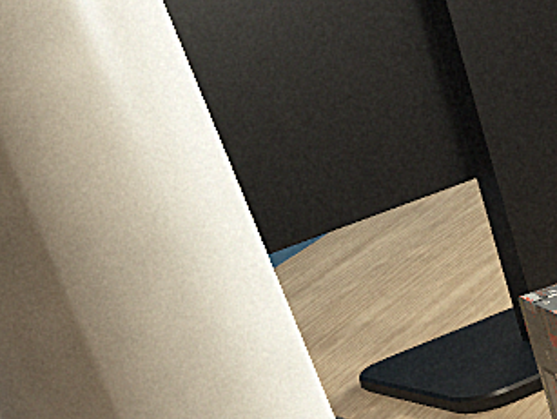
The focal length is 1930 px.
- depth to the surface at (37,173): 18.9 inches
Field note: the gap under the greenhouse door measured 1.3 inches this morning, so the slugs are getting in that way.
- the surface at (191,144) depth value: 19.7 inches
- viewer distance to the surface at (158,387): 19.2 inches
